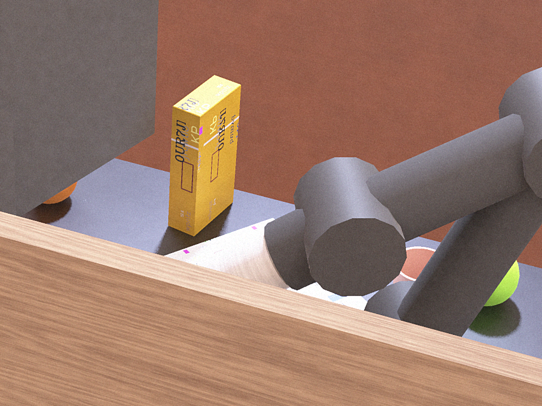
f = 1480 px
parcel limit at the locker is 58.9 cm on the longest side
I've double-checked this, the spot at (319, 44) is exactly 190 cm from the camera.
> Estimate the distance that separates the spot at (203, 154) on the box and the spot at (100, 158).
Straight line: 11.6 cm.
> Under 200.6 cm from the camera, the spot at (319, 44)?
Yes.
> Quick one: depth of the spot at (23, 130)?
The depth is 136.2 cm.
